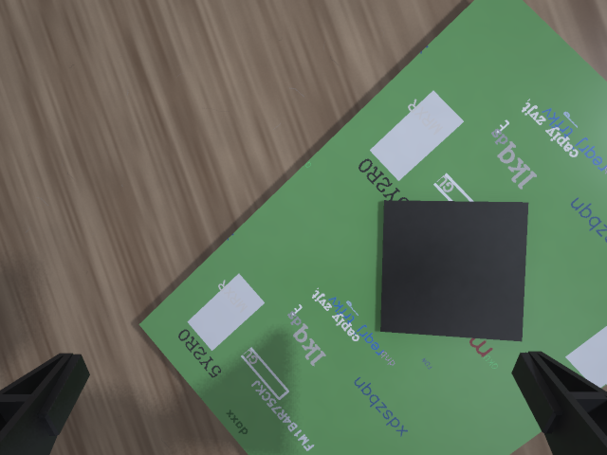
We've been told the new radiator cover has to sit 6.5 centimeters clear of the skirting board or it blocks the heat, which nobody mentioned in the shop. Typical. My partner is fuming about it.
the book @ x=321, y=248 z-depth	18.8 centimeters.
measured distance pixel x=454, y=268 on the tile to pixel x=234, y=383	11.7 centimeters.
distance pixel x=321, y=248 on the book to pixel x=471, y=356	8.1 centimeters.
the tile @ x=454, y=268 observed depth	17.5 centimeters.
